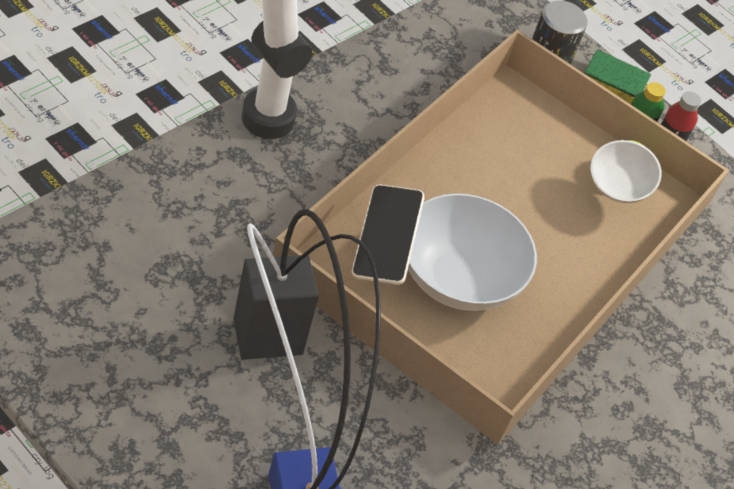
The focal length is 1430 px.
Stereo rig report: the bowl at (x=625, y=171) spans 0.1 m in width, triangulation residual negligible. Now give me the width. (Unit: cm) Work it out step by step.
Physical size: about 10.0 cm, as given
Answer: 10.0 cm
